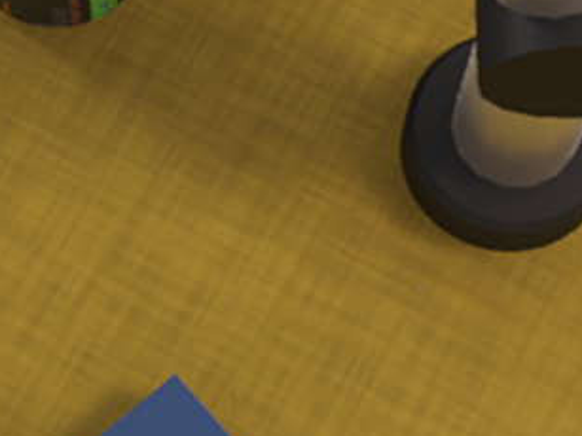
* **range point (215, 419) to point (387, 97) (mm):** 181
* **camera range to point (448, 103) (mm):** 960
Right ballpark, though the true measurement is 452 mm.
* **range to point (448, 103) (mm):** 452
